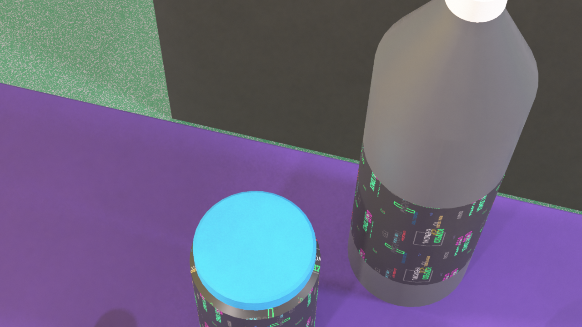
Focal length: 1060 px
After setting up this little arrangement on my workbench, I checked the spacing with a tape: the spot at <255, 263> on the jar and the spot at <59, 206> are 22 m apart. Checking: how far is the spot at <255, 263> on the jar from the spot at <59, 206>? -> 22 m can't be right. It looks like about 22.5 cm.
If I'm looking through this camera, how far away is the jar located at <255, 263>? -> 61.8 cm
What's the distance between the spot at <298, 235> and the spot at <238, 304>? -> 5.4 cm
